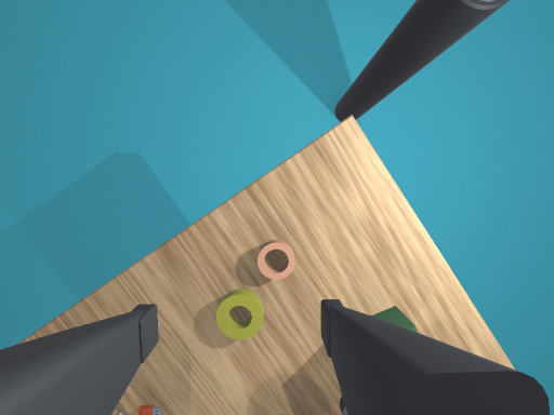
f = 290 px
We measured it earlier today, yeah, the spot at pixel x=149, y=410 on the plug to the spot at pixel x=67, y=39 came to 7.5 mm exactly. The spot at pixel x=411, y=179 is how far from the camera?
1045 mm
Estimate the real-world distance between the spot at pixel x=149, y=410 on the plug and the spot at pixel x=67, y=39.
I think there's been a mix-up: it looks like 1197 mm, not 7.5 mm.
